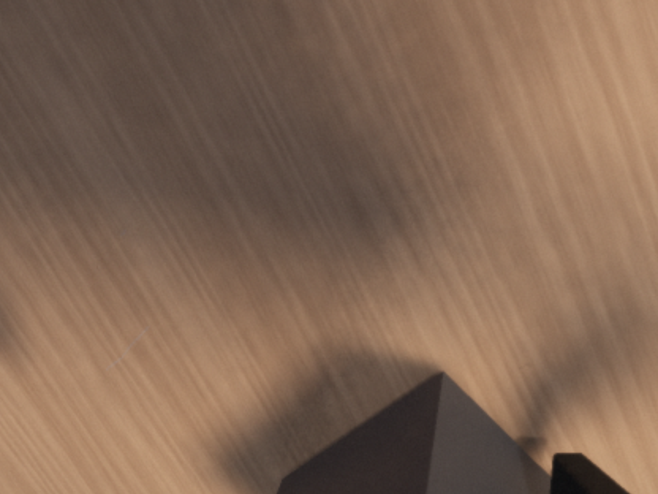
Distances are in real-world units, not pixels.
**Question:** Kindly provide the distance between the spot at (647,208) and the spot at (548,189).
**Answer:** 1.4 centimetres

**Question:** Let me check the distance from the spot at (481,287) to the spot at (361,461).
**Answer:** 3.6 centimetres

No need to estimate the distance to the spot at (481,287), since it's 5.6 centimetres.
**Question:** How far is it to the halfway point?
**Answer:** 2.8 centimetres

